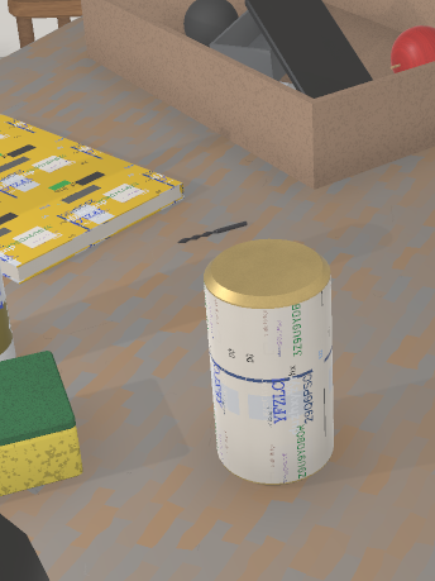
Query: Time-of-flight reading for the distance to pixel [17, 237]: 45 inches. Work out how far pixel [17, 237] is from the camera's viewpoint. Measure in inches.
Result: 45
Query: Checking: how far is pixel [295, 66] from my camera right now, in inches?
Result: 53.9
